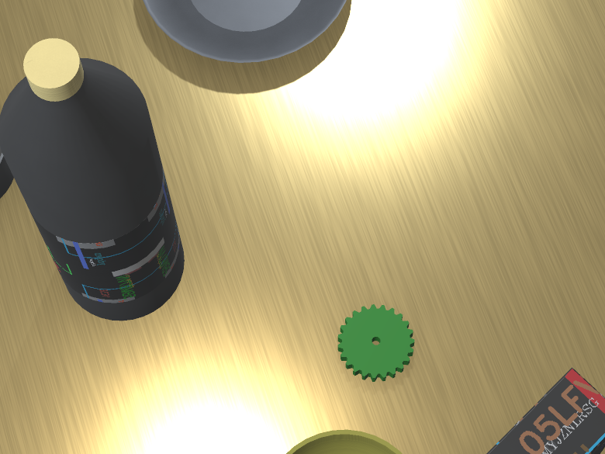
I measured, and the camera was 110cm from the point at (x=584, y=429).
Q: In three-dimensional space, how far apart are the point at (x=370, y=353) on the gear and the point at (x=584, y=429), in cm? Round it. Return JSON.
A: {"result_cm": 30}
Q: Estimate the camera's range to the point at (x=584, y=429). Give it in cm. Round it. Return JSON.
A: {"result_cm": 110}
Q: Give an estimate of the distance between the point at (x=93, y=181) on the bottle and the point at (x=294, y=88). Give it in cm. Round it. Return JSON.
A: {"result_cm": 40}
